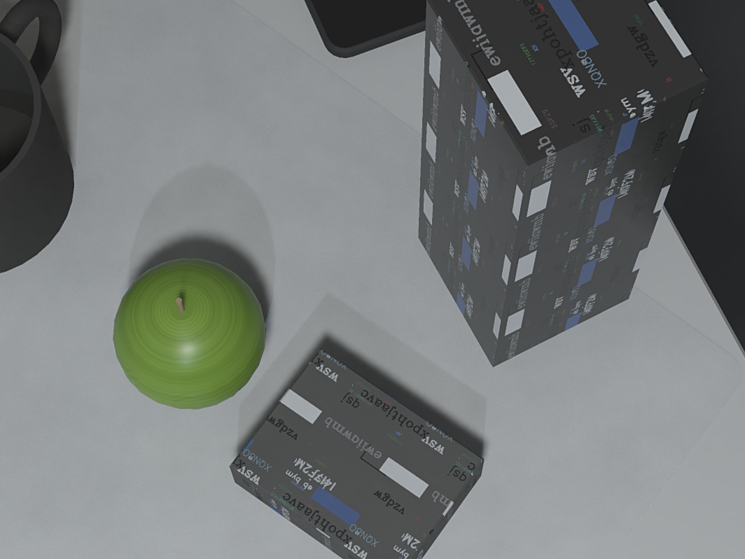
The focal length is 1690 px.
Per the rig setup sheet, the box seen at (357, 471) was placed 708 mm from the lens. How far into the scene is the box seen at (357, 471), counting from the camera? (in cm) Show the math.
Distance ≈ 70.8 cm (from the question)
Answer: 70.8 cm
